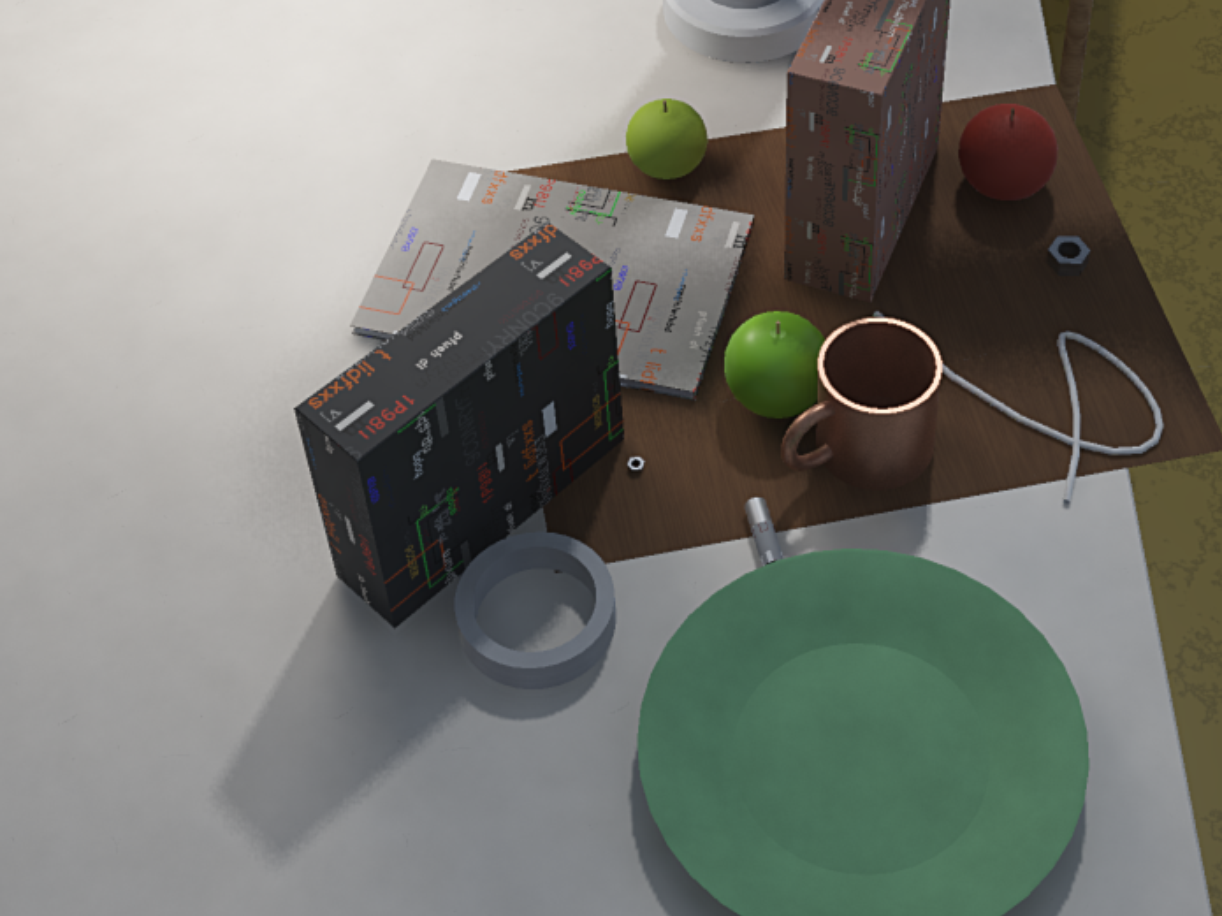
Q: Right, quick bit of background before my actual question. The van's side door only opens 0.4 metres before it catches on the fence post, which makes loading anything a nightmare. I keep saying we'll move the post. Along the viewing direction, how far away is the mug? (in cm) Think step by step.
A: Actual span ≈ 8.0 cm
Opposite edges: (818, 387), (936, 420)
Span in the image = √((936 − 818)² + (420 − 387)²) = 123 px
Focal length ≈ 2120 px
Depth = focal length × actual span ÷ span in the image = 2120 × 8.0 ÷ 123 = 137.9 cm
